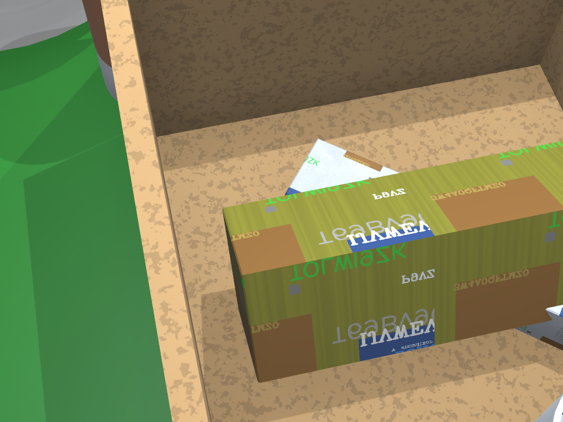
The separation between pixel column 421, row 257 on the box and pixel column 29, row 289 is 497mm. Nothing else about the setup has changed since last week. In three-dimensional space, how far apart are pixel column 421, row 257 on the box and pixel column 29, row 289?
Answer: 497mm.
